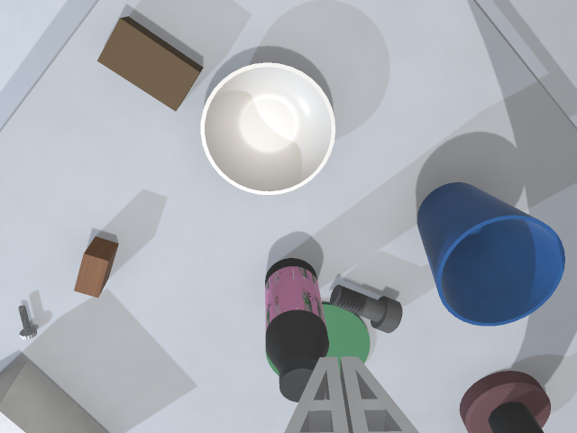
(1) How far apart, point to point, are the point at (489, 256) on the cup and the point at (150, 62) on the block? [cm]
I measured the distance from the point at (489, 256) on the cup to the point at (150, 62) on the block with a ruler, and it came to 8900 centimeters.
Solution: It looks closer to 31 centimeters, so I'd double-check that 8900 centimeters.
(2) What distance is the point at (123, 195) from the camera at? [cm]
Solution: 42 centimeters
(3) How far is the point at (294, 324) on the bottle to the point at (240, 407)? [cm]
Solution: 21 centimeters
